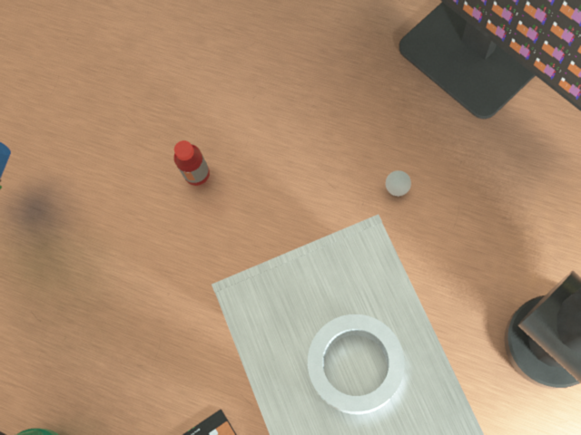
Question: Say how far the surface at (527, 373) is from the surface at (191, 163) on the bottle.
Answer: 62.3 centimetres

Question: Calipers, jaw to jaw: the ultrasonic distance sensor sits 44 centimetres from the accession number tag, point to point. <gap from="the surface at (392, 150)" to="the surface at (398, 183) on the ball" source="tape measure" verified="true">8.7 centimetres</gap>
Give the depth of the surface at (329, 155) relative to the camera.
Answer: 125.8 centimetres

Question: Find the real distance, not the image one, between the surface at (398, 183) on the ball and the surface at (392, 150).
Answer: 8.7 centimetres

